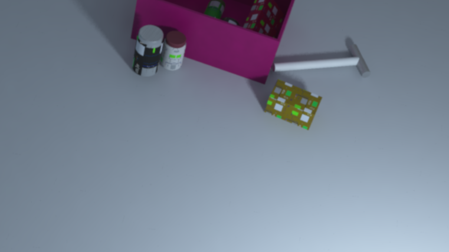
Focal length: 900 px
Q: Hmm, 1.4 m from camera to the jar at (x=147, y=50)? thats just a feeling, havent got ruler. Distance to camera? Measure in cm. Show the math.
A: True size ~ 6.9 cm
Edges: (135, 48), (160, 53)
Apparent size = sqrt((160 - 135)**2 + (53 - 48)**2) = 25 px
Depth = focal length * true size / apparent size = 900 * 6.9 / 25 = 248.4 cm
